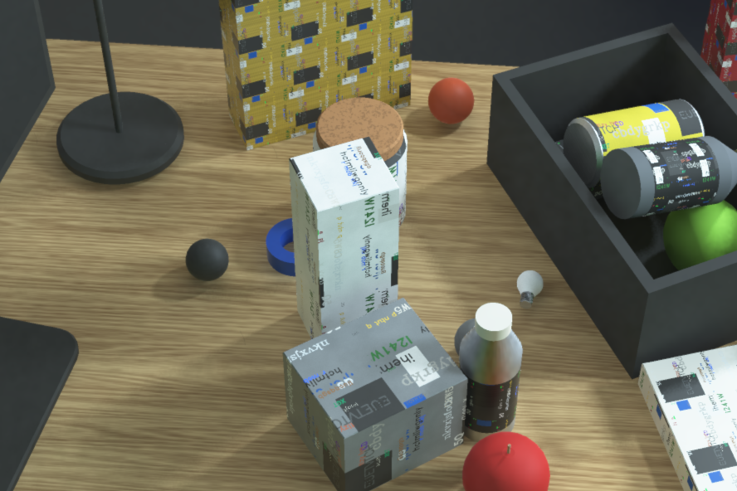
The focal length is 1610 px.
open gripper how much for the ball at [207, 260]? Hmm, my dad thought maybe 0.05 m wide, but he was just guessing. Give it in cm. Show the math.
Distance ≈ 148.1 cm
Opposite edges: (192, 274), (222, 245)
Size in pixels = sqrt((222 - 192)^2 + (274 - 245)^2) = 42 px
Physical size = distance * size in pixels / focal length = 148.1 * 42 / 1610 = 3.9 cm
